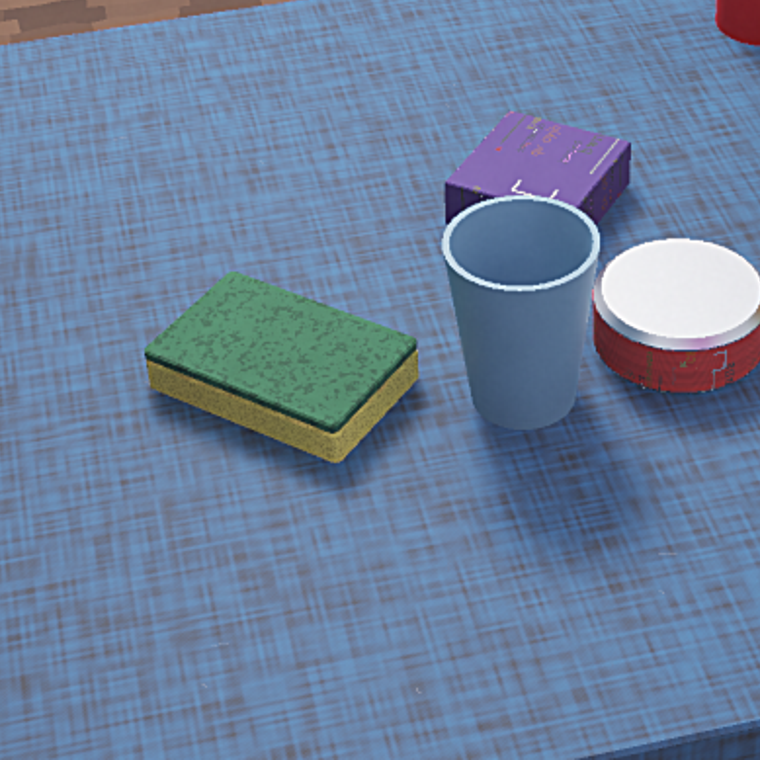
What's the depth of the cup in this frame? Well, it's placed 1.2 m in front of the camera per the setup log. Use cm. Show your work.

Distance = 120.0 cm (as stated)
No estimate is needed, so the answer is 120.0 cm.
